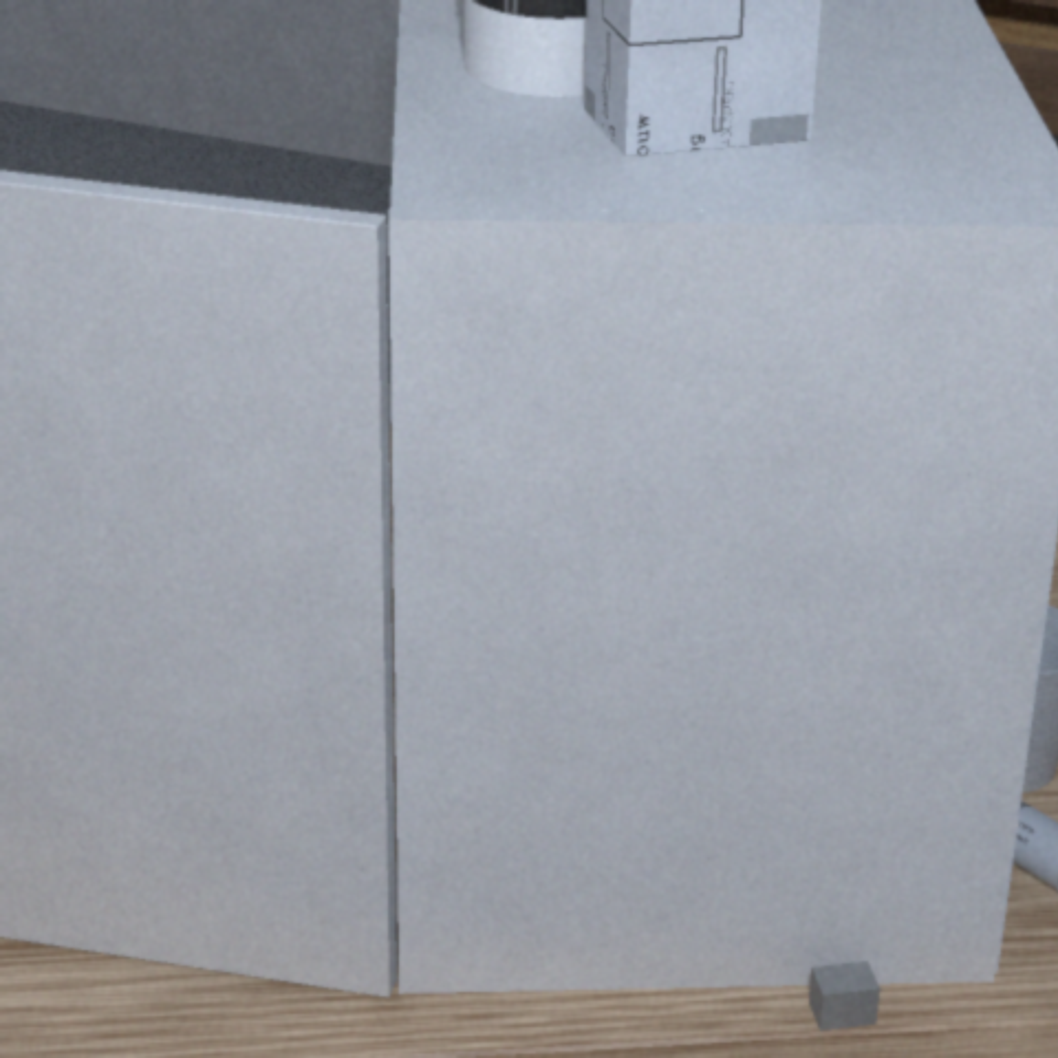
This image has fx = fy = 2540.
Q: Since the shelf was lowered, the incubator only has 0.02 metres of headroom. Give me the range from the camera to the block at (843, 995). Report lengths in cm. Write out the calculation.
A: Actual size ≈ 3.7 cm
Edges: (809, 999), (879, 991)
Size in pixels = √((879 − 809)² + (999 − 991)²) = 70 px
Depth = focal length × actual size / size in pixels = 2540 × 3.7 / 70 = 134.3 cm
